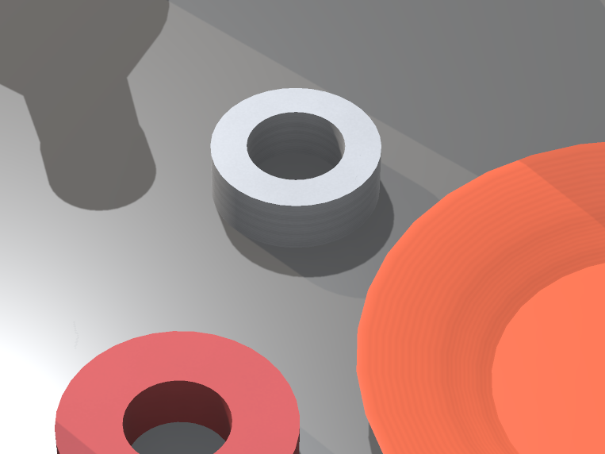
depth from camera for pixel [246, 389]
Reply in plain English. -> Relative to the camera, pixel [246, 389] sits at a depth of 0.726 meters.
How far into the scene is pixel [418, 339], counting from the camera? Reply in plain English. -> Relative to the camera, pixel [418, 339] sits at a depth of 0.749 meters.
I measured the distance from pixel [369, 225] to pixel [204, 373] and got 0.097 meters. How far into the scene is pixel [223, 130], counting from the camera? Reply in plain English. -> Pixel [223, 130] is at a depth of 0.803 meters.
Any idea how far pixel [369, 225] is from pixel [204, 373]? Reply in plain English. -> Measured in 3D, the distance from pixel [369, 225] to pixel [204, 373] is 0.097 meters.
